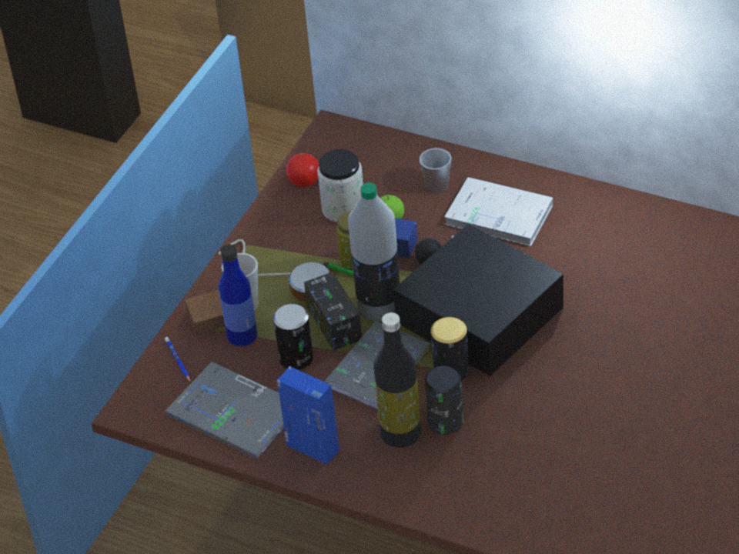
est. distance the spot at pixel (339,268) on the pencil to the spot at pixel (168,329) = 1.2 feet
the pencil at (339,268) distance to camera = 13.2 feet
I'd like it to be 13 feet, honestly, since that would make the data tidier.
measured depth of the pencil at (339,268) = 13.2 feet
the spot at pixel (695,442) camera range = 12 feet
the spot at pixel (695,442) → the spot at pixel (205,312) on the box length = 3.2 feet
